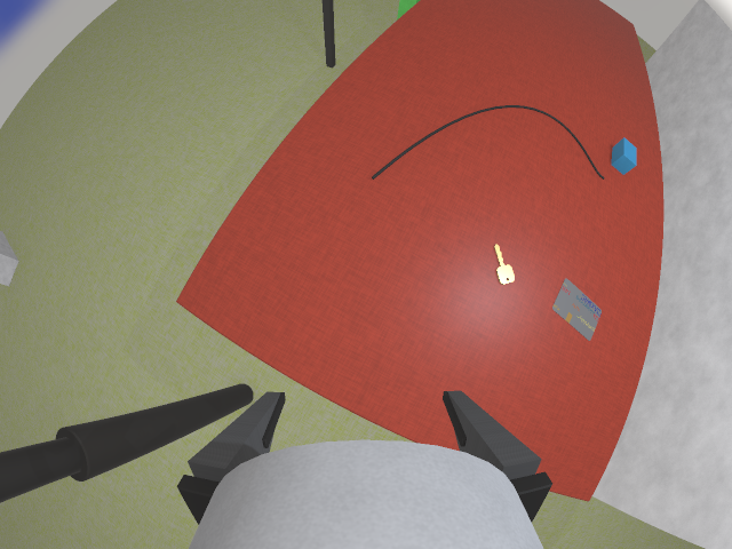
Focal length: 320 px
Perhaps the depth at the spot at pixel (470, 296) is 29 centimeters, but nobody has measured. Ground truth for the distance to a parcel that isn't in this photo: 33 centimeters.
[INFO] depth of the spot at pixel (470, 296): 38 centimeters
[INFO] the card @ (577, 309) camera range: 38 centimeters
